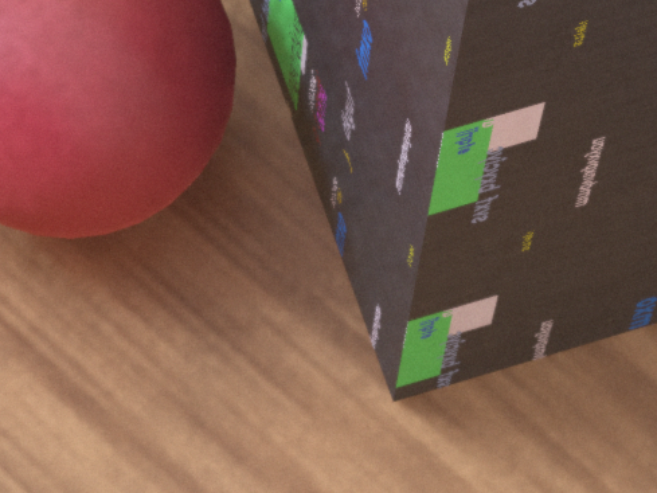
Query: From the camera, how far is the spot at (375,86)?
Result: 419 millimetres or so.
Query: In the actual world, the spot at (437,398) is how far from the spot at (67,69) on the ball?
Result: Roughly 64 millimetres.
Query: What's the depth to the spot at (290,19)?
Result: 459 millimetres or so.
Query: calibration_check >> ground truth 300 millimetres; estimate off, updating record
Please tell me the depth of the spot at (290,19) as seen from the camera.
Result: The stated value is 300 millimetres.
